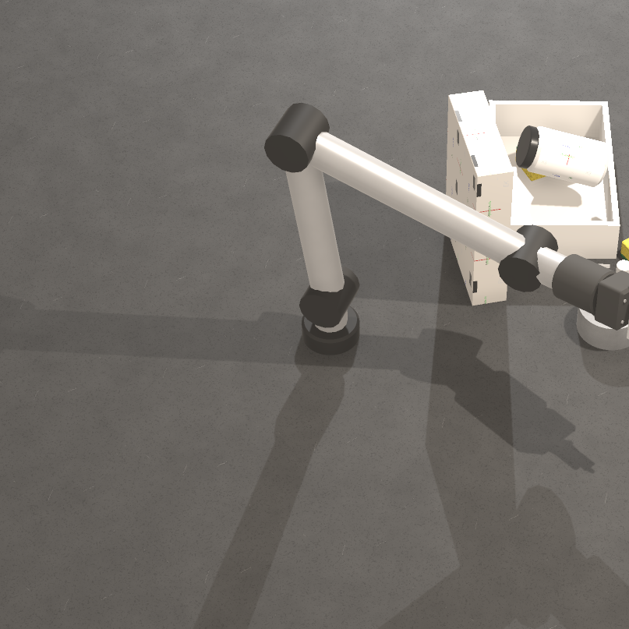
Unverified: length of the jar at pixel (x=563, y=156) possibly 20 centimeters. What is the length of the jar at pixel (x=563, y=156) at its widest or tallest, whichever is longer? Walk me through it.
Distance ≈ 317.7 cm
Opposite edges: (517, 144), (607, 167)
Size in the image = √((607 − 517)² + (167 − 144)²) = 93 px
Focal length ≈ 1980 px
Real size = distance × size in the image / focal length = 317.7 × 93 / 1980 = 14.9 cm
